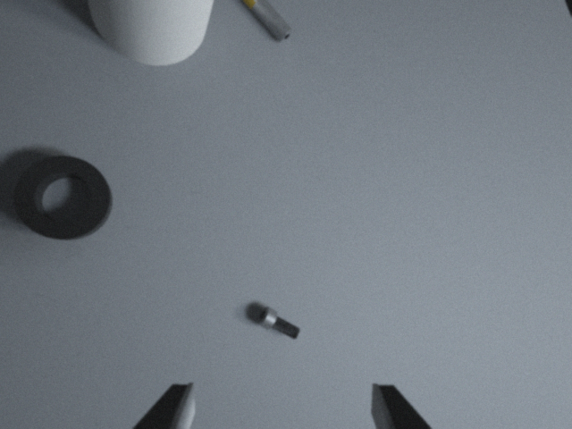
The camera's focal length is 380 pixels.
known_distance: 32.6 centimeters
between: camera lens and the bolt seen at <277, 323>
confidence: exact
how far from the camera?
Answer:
32.6 centimeters
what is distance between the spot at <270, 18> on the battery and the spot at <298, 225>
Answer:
19.3 centimeters
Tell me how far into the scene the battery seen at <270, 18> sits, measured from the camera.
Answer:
35 centimeters
